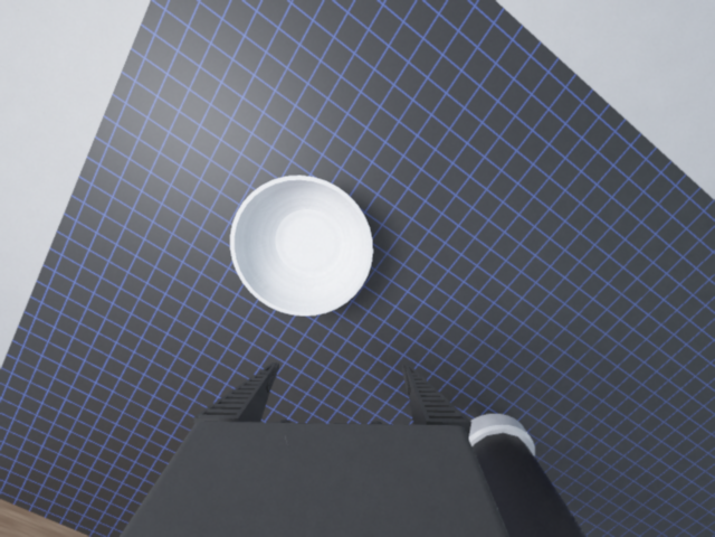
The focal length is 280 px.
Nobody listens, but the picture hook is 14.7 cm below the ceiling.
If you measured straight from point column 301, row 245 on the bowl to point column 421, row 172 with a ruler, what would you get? ~13.8 cm
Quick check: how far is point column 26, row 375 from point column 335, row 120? ~45.7 cm
